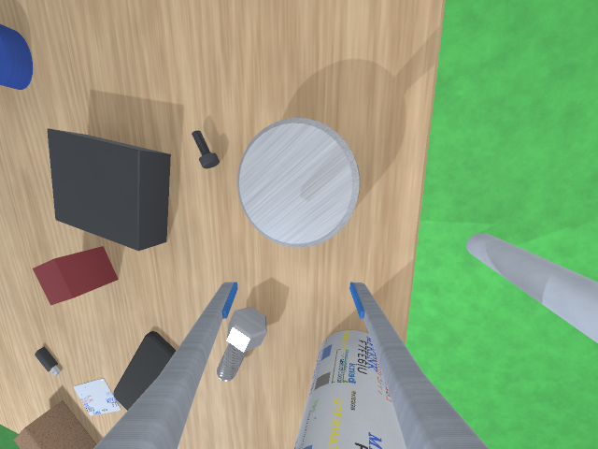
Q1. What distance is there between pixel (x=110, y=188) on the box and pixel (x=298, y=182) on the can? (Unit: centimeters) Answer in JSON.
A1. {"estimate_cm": 17.4}

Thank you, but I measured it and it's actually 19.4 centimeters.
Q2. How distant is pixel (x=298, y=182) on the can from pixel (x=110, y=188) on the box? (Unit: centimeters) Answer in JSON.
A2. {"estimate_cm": 19.4}

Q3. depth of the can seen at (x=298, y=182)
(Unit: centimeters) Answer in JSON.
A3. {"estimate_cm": 15.6}

